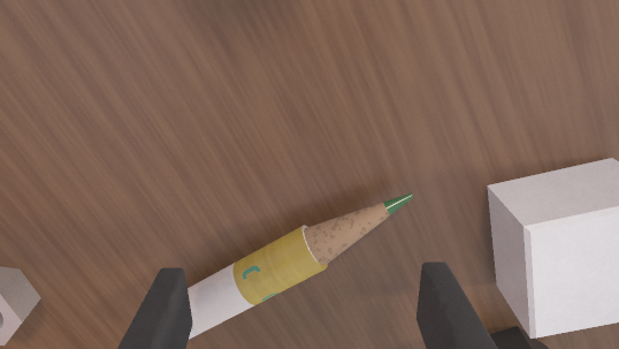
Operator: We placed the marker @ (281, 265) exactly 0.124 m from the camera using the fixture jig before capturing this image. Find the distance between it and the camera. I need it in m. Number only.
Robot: 0.124
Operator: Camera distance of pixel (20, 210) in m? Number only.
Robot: 0.129
